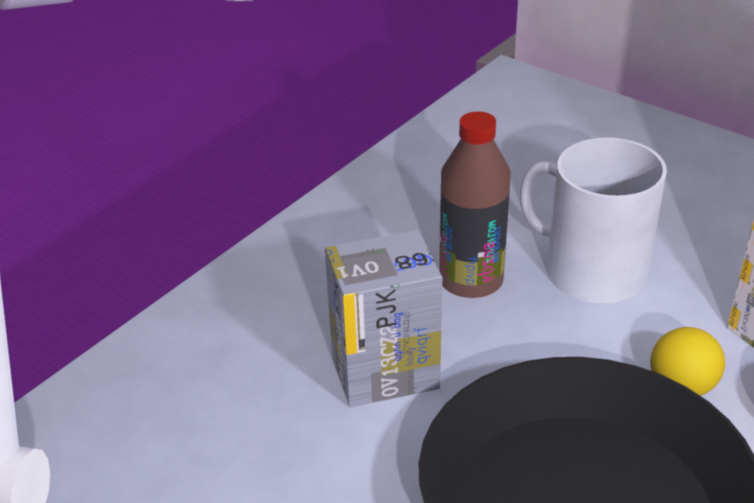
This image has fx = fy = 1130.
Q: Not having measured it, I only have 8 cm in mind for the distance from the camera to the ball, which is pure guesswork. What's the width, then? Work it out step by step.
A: Depth ≈ 88.7 cm
Opposite edges: (657, 340), (723, 373)
Size in the image = √((723 − 657)² + (373 − 340)²) = 74 px
Physical size = depth × size in the image / focal length = 88.7 × 74 / 1130 = 5.8 cm
